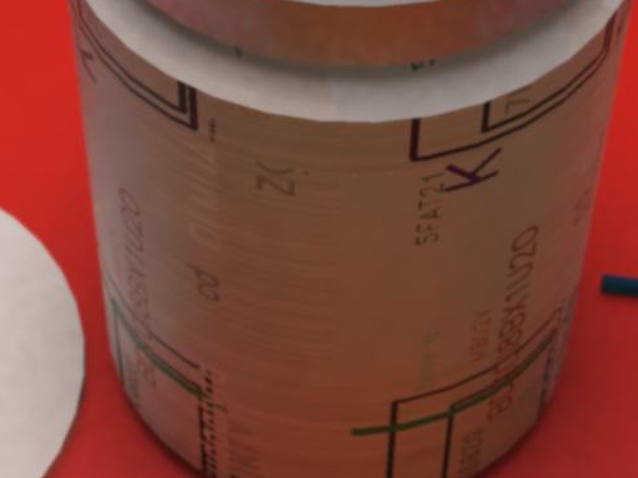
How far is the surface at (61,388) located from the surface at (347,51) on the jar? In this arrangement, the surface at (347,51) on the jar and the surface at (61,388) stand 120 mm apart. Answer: 120 mm
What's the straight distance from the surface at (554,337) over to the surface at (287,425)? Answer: 47 mm
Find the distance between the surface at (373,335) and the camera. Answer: 293 mm
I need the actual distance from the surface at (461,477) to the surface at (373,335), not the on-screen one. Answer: 51 mm
